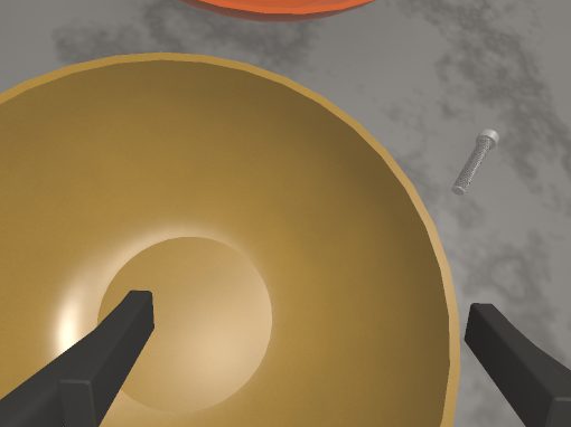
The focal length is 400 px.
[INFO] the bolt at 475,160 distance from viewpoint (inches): 7.3
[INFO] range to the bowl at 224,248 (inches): 6.2
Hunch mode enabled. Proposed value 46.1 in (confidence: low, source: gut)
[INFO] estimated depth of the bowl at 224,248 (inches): 6.2
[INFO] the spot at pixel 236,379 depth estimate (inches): 5.6
